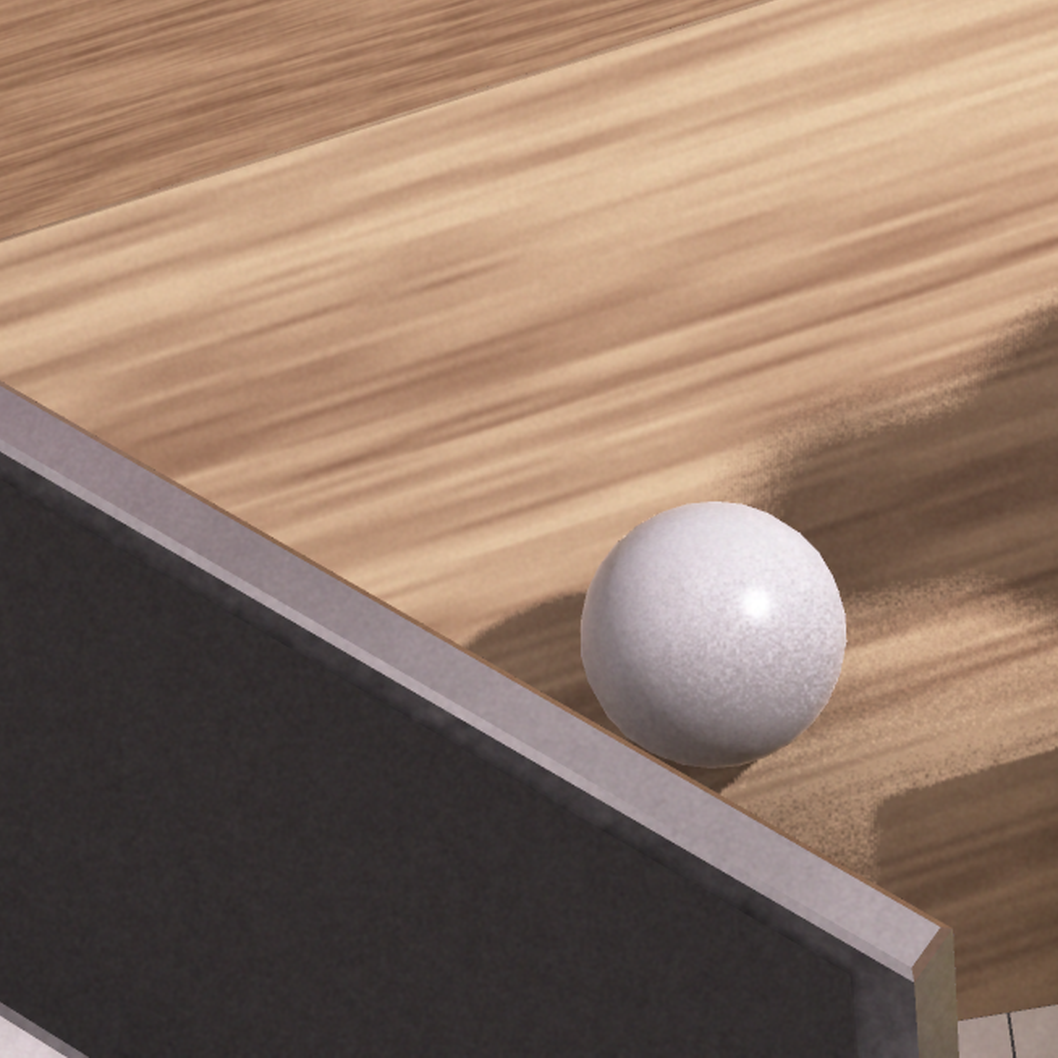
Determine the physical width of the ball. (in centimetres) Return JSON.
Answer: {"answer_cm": 4.2}
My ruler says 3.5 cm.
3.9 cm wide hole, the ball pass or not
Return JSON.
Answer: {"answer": true}
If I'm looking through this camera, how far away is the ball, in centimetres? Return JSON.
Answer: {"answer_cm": 64.9}
